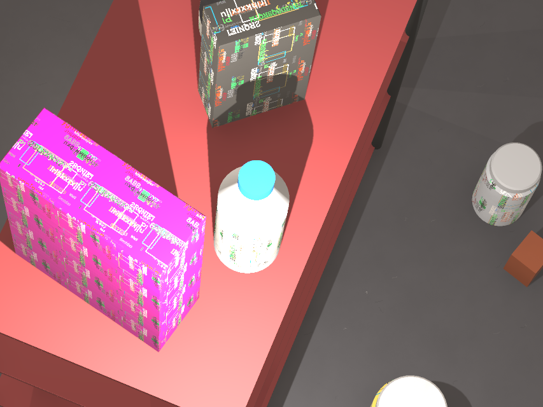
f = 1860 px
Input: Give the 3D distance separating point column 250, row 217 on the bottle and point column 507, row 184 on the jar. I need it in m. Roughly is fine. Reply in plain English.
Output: Just about 0.6 meters.
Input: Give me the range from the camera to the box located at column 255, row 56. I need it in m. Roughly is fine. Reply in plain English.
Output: The camera is 1.6 meters from the box located at column 255, row 56.
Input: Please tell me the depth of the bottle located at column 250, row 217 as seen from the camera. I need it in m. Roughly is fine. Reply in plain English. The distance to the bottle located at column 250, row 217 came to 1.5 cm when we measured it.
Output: Roughly 1.5 meters. The 1.5 cm figure must have the wrong number or unit.
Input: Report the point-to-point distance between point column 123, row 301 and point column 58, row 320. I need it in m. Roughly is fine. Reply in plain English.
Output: Around 0.1 meters, point to point.
